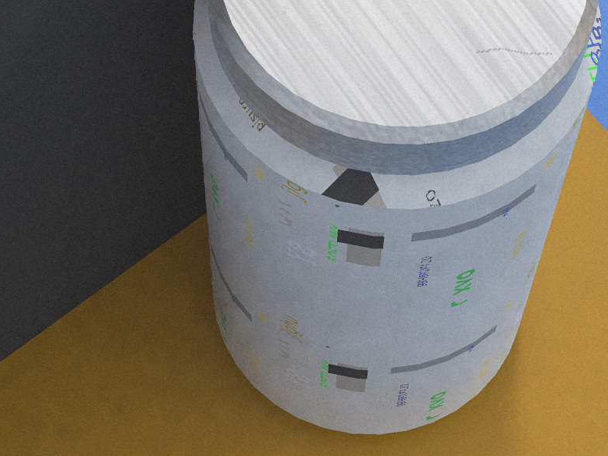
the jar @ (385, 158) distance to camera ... 31.6 cm
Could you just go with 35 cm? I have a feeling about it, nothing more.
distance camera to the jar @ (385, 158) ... 31.6 cm
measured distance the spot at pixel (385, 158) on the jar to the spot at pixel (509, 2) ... 3.1 cm
